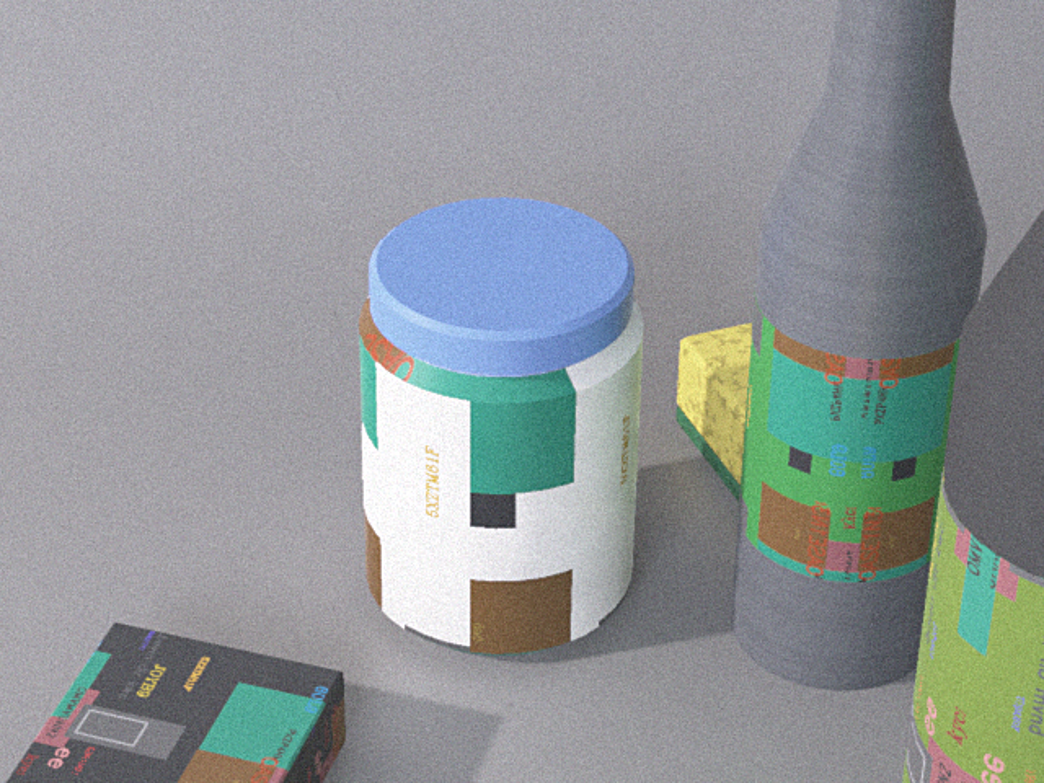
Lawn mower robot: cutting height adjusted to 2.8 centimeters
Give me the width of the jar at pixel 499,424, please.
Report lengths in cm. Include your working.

Distance ~ 73.8 cm
Opposite edges: (362, 426), (638, 426)
Apparent size = 638 - 362 = 276 px
Focal length ~ 2610 px
Physical size = distance * apparent size / focal length = 73.8 * 276 / 2610 = 7.8 cm
